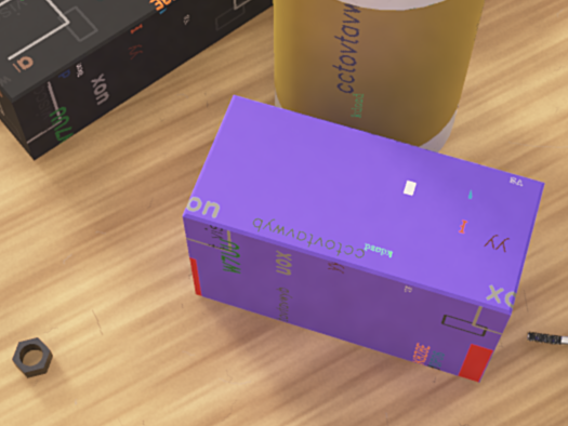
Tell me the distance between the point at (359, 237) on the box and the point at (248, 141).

1.6 inches.

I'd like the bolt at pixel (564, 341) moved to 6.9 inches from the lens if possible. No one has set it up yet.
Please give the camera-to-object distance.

12.8 inches.

